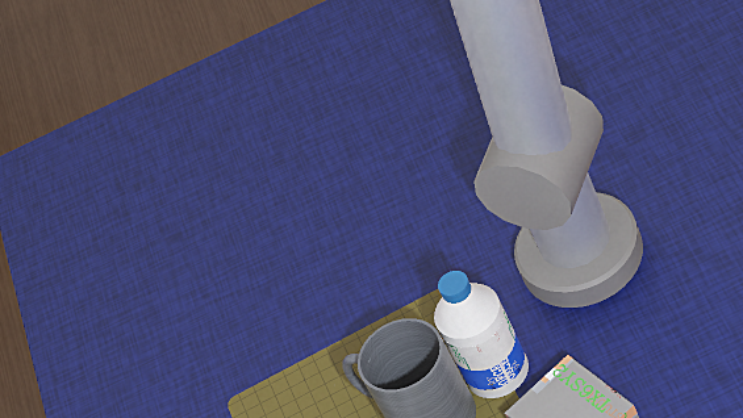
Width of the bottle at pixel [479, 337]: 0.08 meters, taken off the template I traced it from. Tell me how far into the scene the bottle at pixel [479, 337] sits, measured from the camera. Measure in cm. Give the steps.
Actual size = 8.0 cm (from the question)
Edges: (448, 347), (507, 318)
Apparent size = √((507 - 448)² + (347 - 318)²) = 66 px
Focal length ≈ 2100 px
Distance = focal length · actual size / apparent size = 2100 · 8.0 / 66 = 254.5 cm
